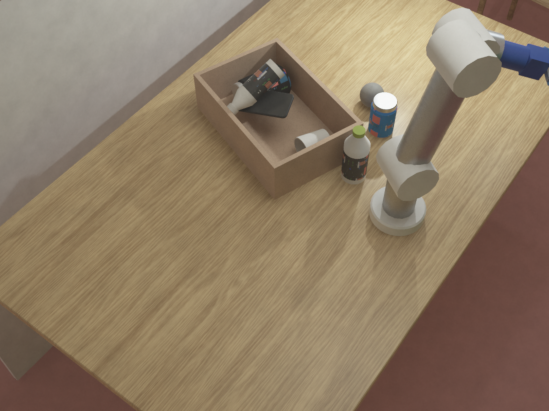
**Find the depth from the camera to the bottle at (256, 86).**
5.7 feet

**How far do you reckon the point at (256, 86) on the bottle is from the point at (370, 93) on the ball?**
1.1 feet

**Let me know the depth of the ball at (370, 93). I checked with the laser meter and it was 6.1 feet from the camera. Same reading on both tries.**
6.1 feet

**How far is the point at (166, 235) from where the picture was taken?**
5.5 feet

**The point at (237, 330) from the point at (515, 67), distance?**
2.7 feet

